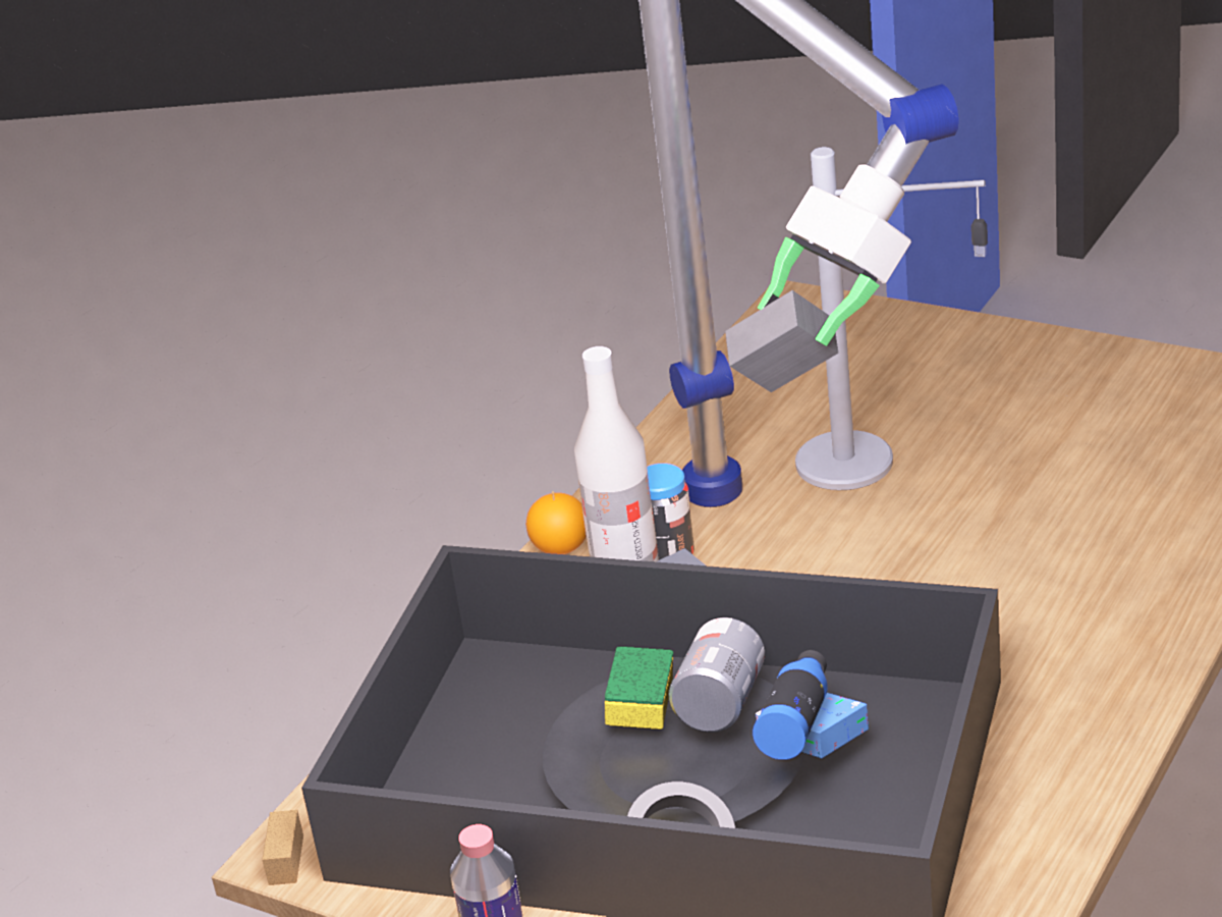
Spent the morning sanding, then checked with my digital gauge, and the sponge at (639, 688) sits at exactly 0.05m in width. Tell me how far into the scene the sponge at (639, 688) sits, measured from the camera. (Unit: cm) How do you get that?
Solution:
Actual size ≈ 5.0 cm (given)
Opposite edges: (607, 685), (670, 689)
Size in the image = √((670 - 607)² + (689 - 685)²) = 63 px
Focal length ≈ 2370 px
Distance from the camera = focal length × actual size / size in the image = 2370 × 5.0 / 63 = 188.1 cm
